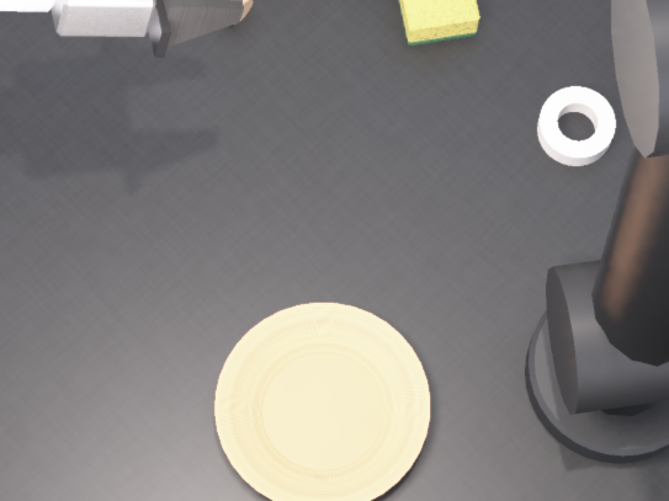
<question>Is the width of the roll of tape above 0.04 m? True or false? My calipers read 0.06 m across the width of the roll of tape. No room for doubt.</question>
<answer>True.</answer>
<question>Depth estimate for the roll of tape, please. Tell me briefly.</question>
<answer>1.66 m.</answer>
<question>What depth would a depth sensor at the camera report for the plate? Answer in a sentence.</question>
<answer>It's 1.57 m away.</answer>
